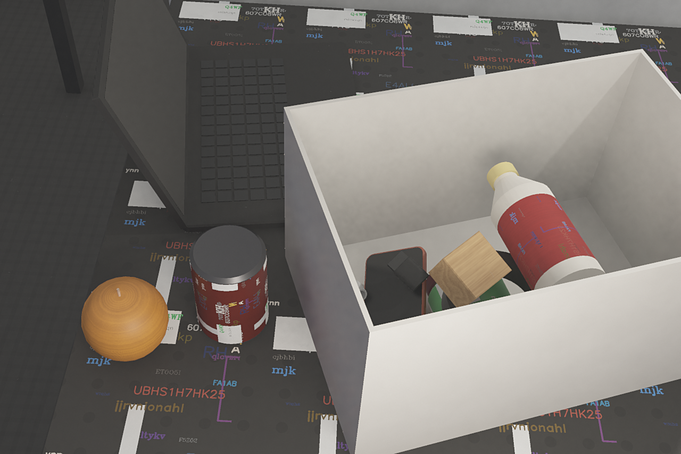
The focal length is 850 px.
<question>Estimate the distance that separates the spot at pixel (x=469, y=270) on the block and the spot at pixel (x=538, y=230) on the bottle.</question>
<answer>3.1 in</answer>
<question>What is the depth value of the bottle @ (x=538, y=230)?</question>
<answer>30.7 in</answer>
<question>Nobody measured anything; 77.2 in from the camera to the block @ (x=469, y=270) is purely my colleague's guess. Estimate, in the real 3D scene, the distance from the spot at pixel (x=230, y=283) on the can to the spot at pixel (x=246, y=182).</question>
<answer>9.5 in</answer>
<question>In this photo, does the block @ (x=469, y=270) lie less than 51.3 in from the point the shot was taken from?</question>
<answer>Yes</answer>
